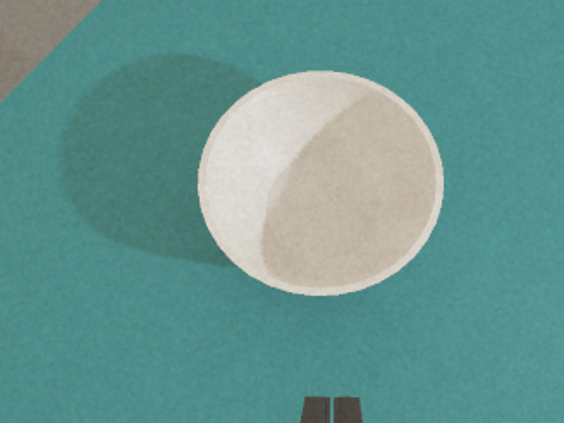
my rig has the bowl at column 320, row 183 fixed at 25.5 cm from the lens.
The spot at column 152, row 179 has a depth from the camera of 26.7 cm.
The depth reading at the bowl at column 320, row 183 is 25.5 cm.
